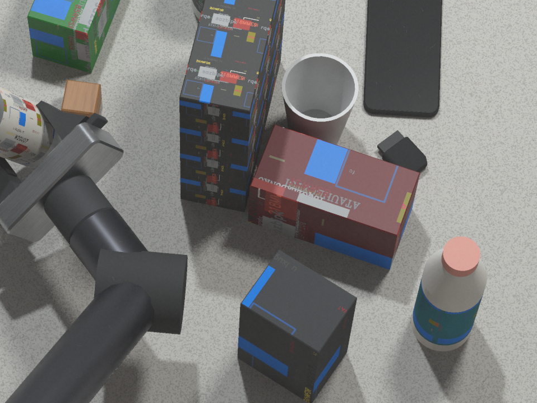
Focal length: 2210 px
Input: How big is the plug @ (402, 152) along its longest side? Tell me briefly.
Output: Approximately 0.04 meters.
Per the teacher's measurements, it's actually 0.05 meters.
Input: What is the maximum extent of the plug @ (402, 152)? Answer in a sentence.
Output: No need to estimate: it's 0.05 meters.
